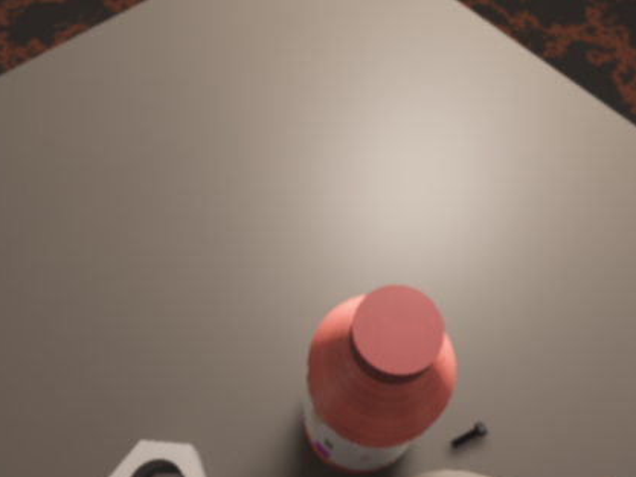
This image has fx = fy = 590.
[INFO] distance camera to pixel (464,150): 0.388 m
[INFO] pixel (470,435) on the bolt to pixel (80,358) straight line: 0.202 m
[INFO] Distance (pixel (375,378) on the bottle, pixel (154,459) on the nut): 0.135 m
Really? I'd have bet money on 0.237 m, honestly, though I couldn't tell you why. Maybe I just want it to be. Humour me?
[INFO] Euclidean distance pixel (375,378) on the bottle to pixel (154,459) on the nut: 0.135 m
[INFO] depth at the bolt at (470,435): 0.298 m
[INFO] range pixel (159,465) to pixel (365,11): 0.338 m
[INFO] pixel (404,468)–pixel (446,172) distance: 0.182 m
